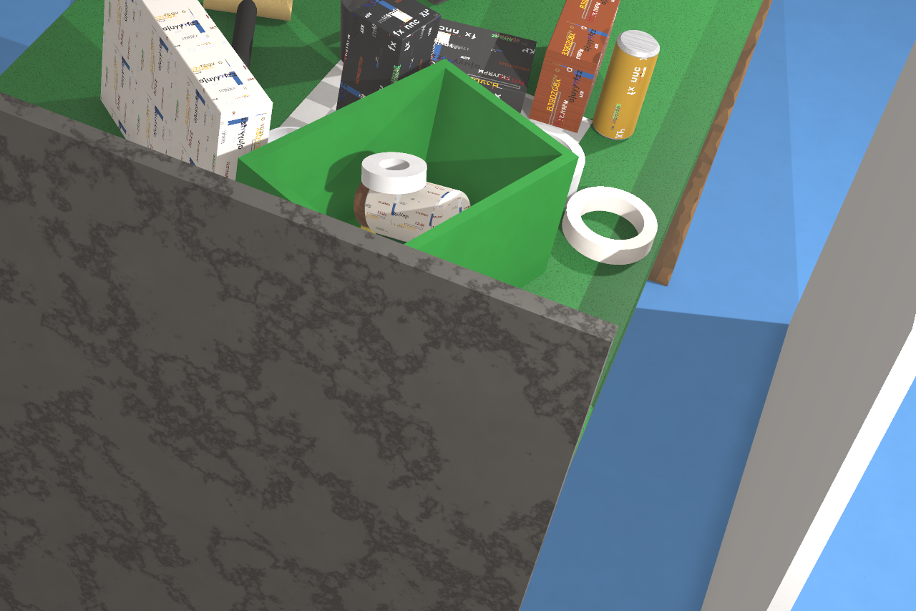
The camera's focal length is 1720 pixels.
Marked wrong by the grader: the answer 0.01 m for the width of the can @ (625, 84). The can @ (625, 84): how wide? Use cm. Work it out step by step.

Distance ≈ 206.8 cm
Edge pixels: (604, 78), (645, 91)
Size in pixels = √((645 - 604)² + (91 - 78)²) = 43 px
Physical size = distance × size in pixels / focal length = 206.8 × 43 / 1720 = 5.2 cm
